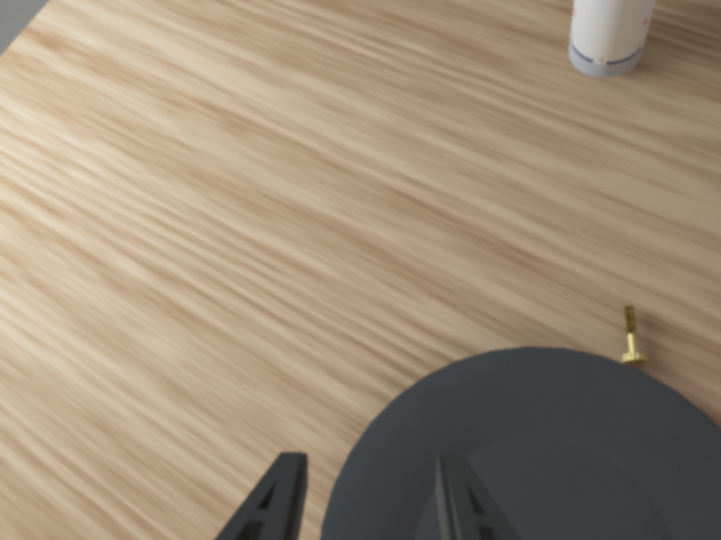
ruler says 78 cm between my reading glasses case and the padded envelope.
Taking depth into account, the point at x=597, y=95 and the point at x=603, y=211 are 10 cm apart.
